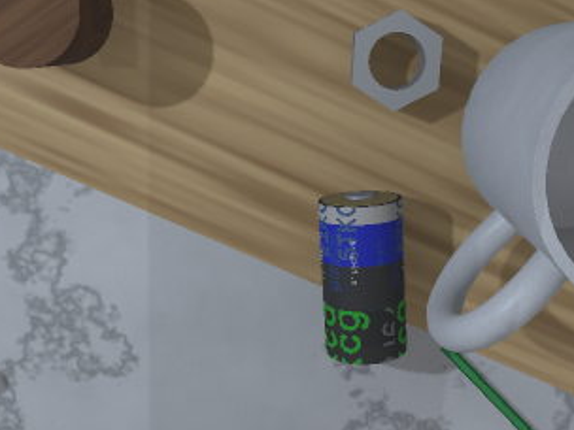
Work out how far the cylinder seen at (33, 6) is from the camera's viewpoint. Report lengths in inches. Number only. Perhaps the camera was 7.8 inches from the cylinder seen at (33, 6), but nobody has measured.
8.6

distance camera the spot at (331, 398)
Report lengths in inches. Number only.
11

